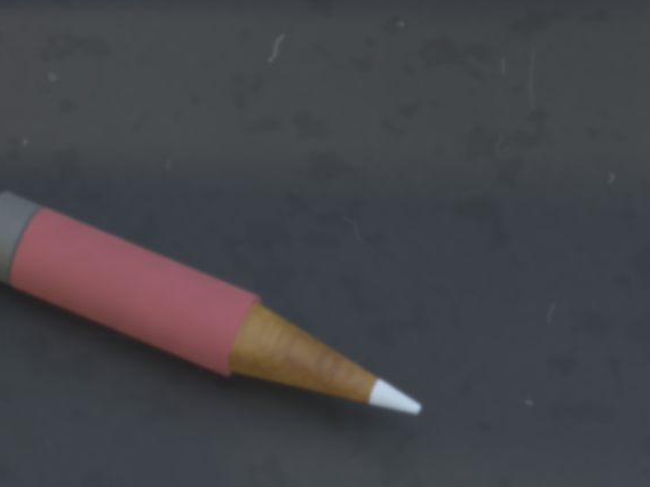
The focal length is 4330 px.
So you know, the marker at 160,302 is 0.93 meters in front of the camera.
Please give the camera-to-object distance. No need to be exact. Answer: 0.93 meters.
